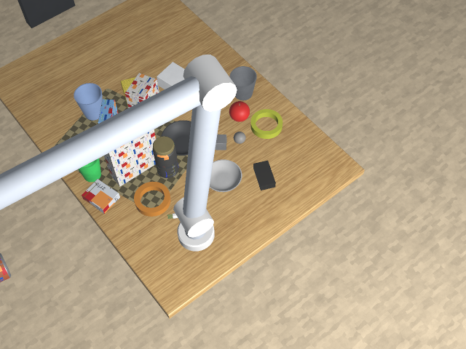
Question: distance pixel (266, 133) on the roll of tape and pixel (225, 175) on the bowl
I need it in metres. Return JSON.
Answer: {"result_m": 0.2}

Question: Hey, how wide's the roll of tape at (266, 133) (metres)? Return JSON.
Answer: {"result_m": 0.1}

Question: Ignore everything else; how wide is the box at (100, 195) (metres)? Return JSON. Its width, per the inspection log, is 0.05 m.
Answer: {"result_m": 0.05}

